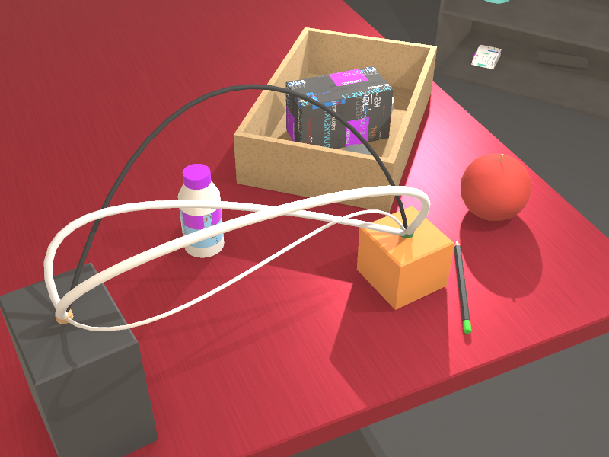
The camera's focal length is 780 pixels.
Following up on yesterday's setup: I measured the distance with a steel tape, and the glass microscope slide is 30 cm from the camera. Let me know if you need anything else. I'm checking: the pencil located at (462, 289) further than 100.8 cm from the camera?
No.

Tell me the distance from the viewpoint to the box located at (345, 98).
Roughly 100.5 cm.

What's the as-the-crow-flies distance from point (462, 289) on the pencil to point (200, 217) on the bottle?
Roughly 29.7 cm.

